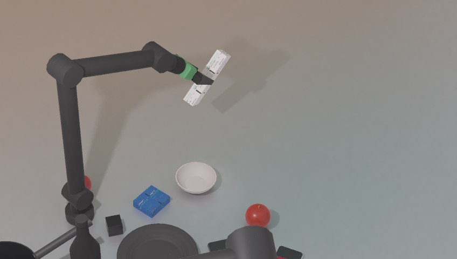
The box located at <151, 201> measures 9 cm across.
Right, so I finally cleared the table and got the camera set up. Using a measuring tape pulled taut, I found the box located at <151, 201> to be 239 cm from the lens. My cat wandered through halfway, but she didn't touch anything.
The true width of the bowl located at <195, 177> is 12 cm.
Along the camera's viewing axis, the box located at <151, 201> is 239 cm out.
